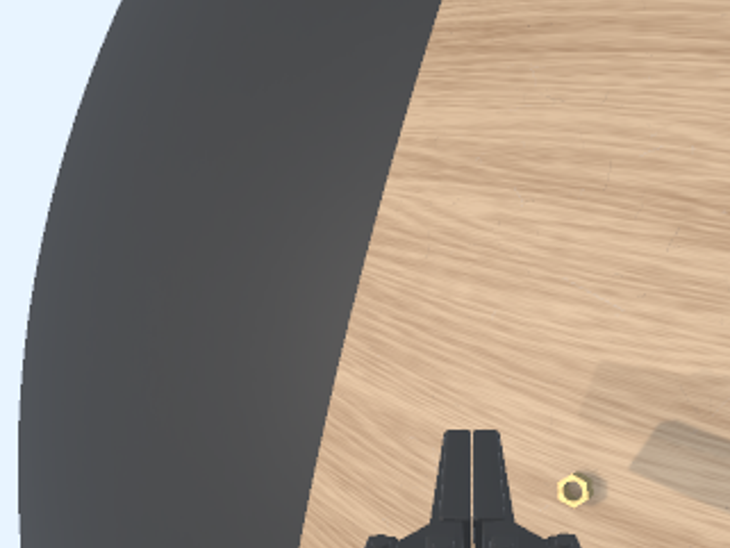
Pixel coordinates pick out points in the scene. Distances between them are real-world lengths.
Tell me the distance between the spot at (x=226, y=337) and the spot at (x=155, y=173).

approx 98.5 cm

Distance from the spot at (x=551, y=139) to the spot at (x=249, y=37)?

That's roughly 181.6 cm.

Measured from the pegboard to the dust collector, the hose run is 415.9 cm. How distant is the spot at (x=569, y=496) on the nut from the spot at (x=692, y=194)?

It comes to 13.4 cm.

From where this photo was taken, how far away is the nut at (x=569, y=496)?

Roughly 19.5 cm.

